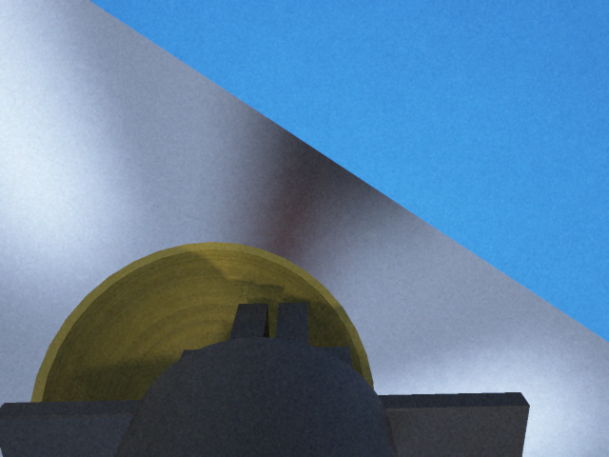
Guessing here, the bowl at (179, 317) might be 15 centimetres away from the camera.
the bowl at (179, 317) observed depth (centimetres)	18.2
